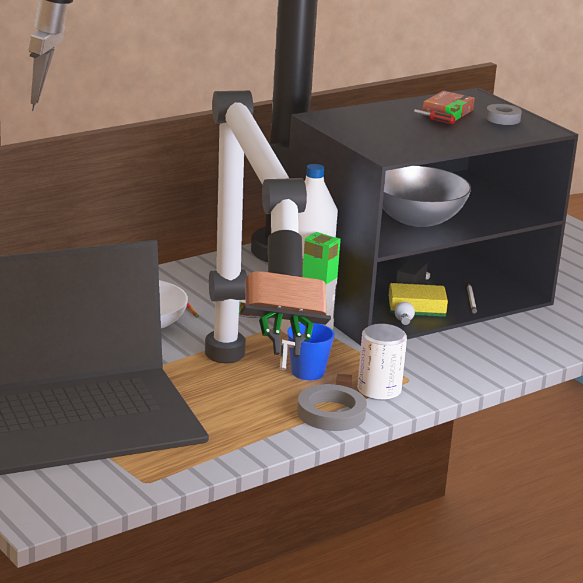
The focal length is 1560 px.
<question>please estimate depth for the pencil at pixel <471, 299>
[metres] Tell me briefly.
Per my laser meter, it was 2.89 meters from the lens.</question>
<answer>2.89 meters.</answer>
